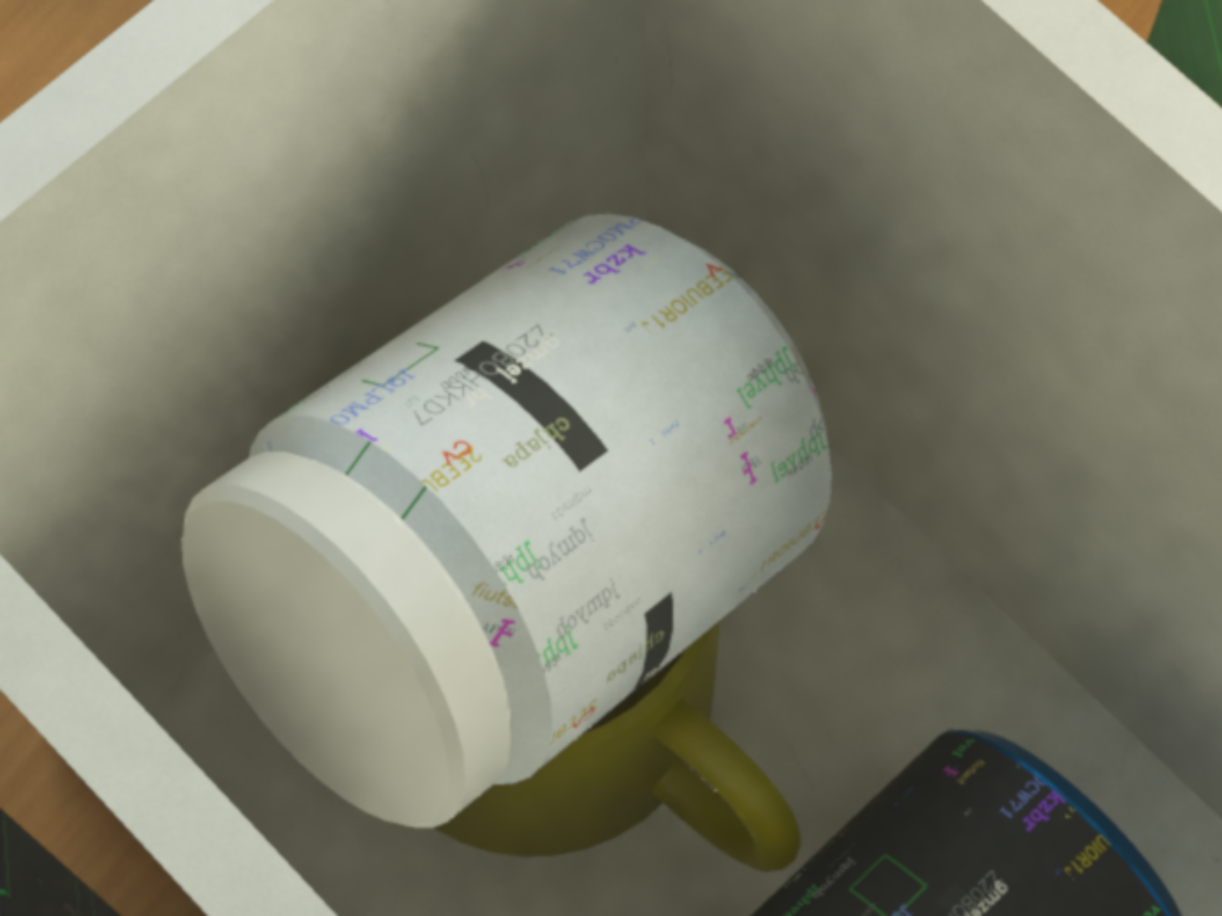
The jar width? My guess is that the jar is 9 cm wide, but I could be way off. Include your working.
Distance from the camera ≈ 43.5 cm
Endpoints: (379, 348), (649, 678)
Size in the image = √((649 - 379)² + (678 - 348)²) = 426 px
Focal length ≈ 2440 px
Actual size = distance from the camera · size in the image / focal length = 43.5 · 426 / 2440 = 7.6 cm
